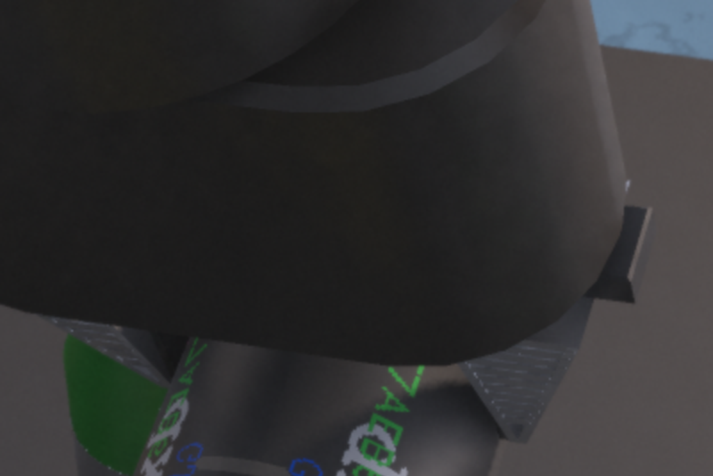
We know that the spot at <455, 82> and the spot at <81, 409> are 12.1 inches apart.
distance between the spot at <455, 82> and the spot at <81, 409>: 12.1 inches
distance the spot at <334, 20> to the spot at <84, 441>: 12.3 inches
